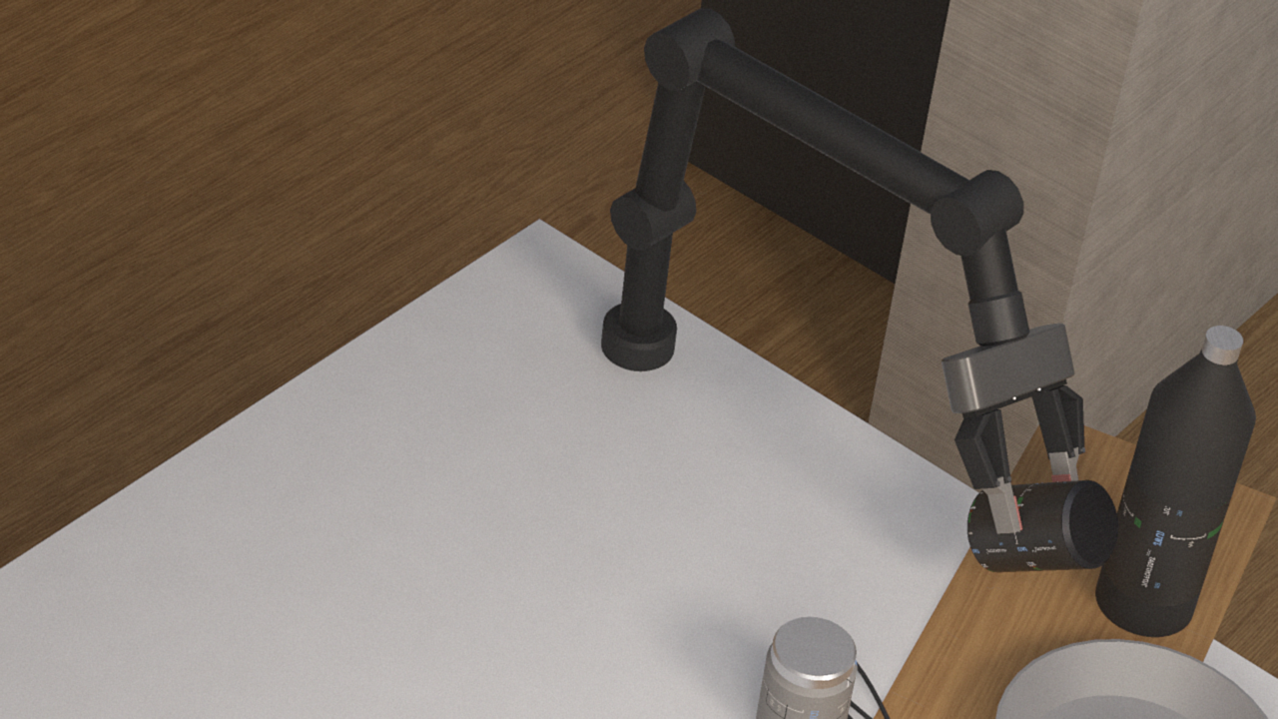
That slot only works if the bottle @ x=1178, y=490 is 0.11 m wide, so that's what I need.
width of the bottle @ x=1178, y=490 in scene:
0.09 m
